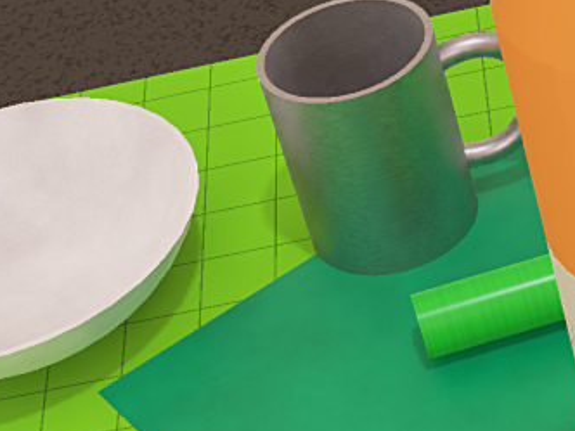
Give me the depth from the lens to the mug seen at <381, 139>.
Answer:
874mm
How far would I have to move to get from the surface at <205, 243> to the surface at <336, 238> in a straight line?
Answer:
74mm
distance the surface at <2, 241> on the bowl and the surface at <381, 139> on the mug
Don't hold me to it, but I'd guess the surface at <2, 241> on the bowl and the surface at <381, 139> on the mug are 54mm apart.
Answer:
199mm
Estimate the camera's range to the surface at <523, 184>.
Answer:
936mm
